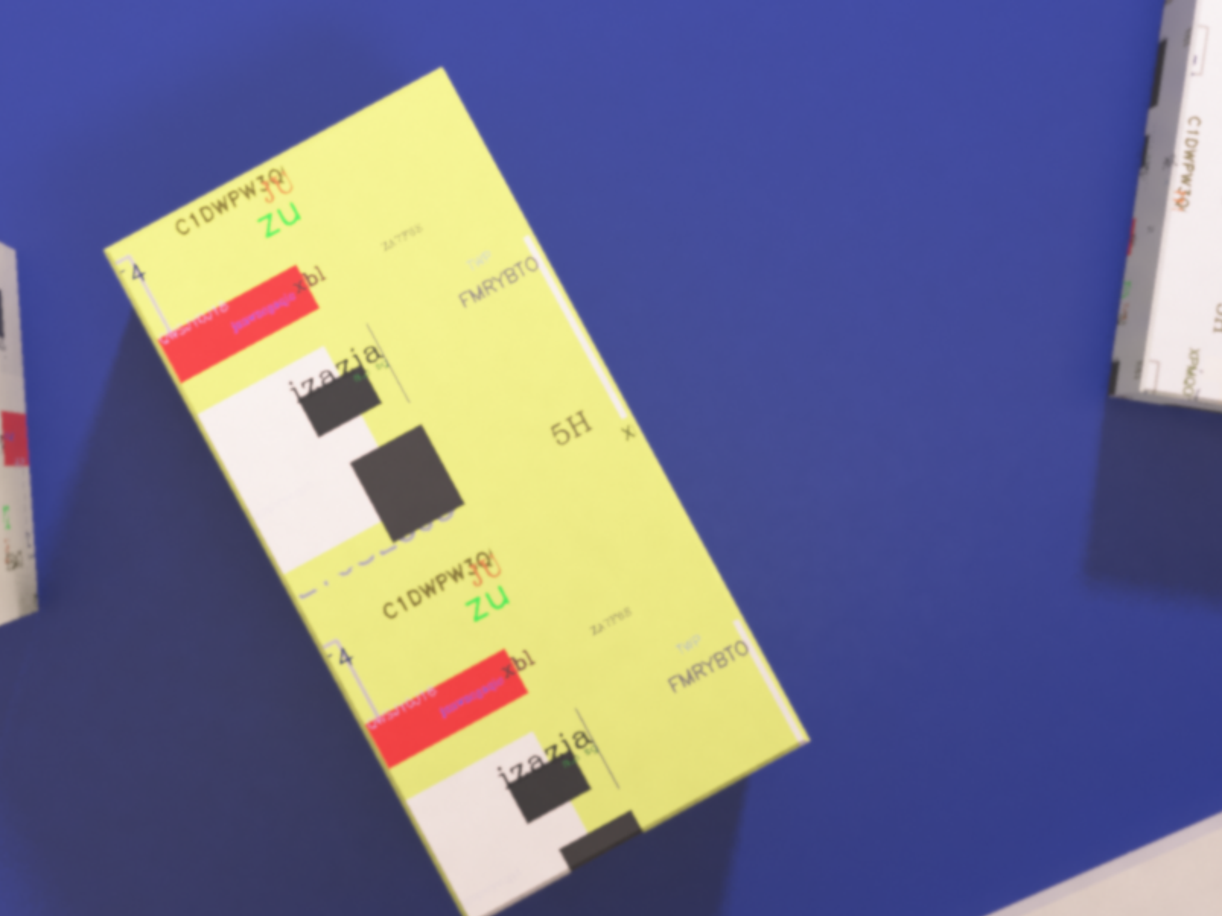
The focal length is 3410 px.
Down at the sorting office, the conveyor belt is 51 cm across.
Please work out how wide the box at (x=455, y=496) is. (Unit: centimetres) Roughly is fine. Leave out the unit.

6

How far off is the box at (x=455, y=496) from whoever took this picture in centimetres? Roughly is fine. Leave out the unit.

55

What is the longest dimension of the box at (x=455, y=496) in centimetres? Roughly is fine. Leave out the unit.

12

